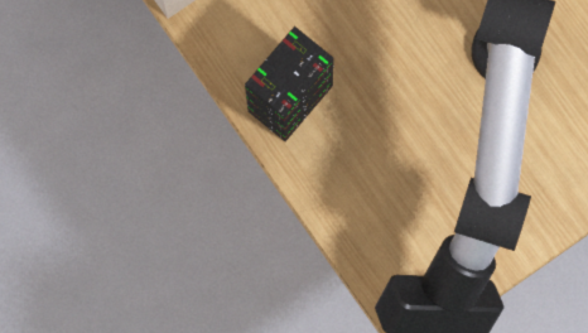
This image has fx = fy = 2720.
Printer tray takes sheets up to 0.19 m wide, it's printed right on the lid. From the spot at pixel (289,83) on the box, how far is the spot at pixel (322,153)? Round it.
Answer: about 0.2 m
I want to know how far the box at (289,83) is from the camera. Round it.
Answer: about 3.4 m
